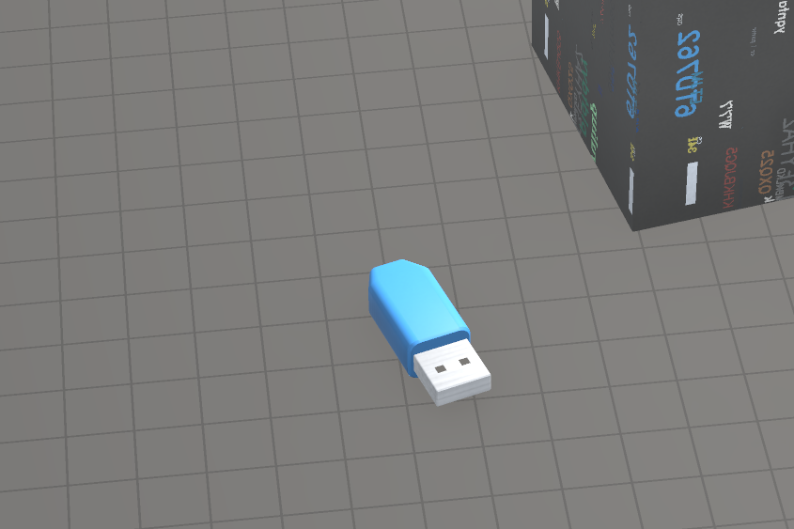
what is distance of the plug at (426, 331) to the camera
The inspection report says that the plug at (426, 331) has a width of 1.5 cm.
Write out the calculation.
Actual span = 1.5 cm (from the question)
Endpoints: (395, 351), (457, 312)
Span in pixels = √((457 - 395)² + (351 - 312)²) = 73 px
Focal length ≈ 3030 px
Depth = focal length × actual span / span in pixels = 3030 × 1.5 / 73 = 62.3 cm
